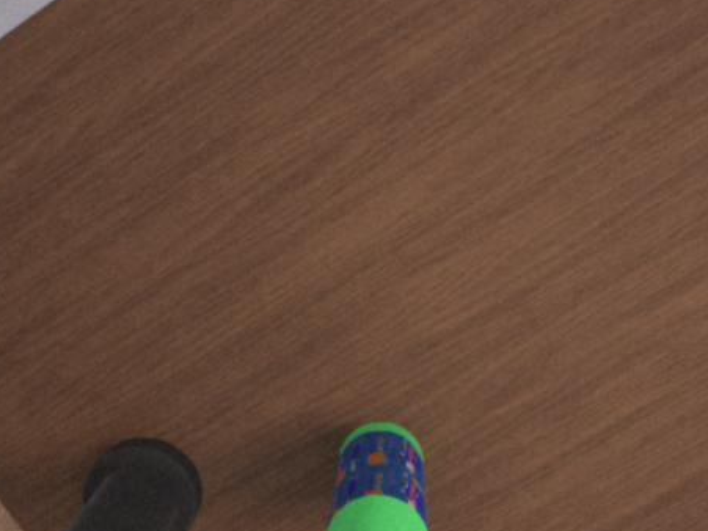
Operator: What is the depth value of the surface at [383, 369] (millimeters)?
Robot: 621 mm
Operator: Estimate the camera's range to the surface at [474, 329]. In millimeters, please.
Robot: 610 mm
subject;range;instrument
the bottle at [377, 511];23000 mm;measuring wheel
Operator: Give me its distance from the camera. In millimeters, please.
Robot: I think there's been a mix-up: it looks like 499 mm, not 23000 mm.
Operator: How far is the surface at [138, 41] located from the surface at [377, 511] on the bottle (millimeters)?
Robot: 365 mm
